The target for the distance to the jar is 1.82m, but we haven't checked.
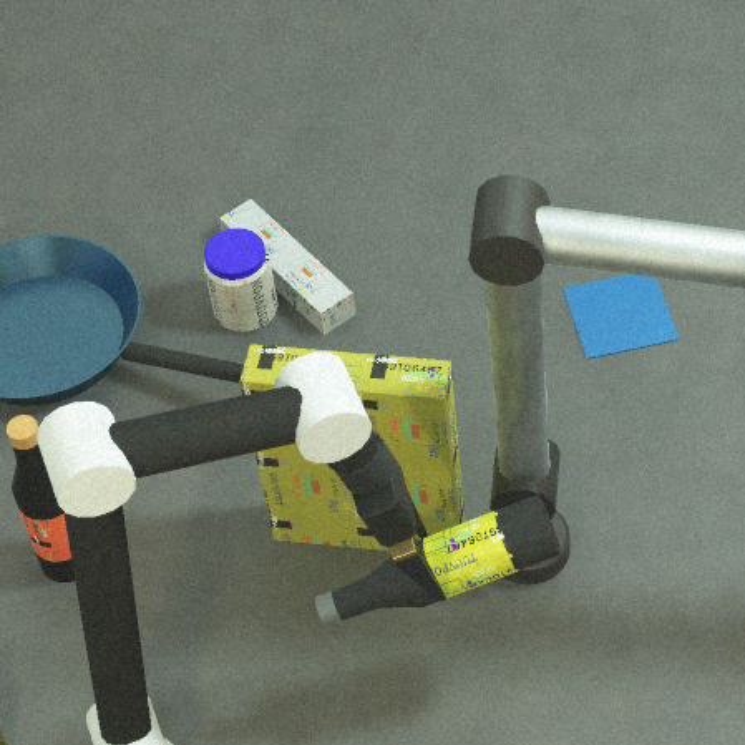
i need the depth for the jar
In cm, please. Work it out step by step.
Real size: about 11.7 cm
Edge pixels: (229, 229), (250, 329)
Size in the image = sqrt((250 - 229)^2 + (329 - 229)^2) = 102 px
Focal length: about 2160 px
Distance from the camera = focal length * real size / size in the image = 2160 * 11.7 / 102 = 247.8 cm
